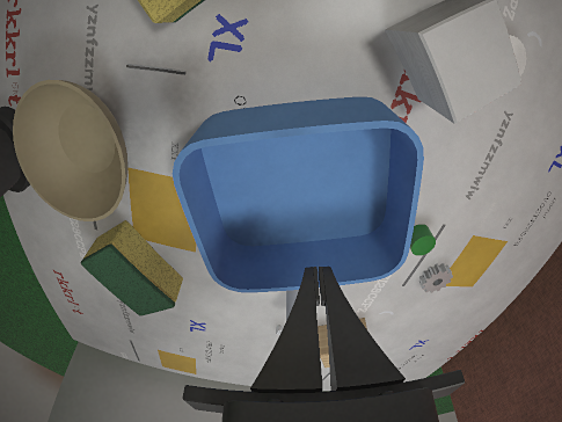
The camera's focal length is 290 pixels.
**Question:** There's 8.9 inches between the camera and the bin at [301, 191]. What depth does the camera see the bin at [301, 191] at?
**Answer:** 8.9 inches

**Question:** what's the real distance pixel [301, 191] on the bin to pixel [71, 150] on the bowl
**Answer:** 8.1 inches

